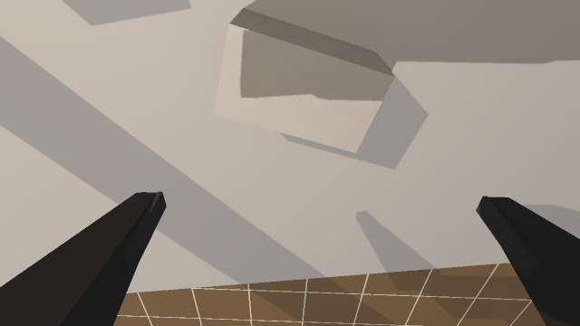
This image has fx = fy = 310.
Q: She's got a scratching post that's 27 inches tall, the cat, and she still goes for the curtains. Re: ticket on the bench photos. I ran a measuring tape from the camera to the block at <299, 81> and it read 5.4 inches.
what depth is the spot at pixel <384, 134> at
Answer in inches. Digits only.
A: 7.8
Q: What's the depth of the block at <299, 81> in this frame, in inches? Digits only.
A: 5.4
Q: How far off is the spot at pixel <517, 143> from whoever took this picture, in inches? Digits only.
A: 7.8
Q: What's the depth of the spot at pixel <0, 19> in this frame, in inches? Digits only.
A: 6.4
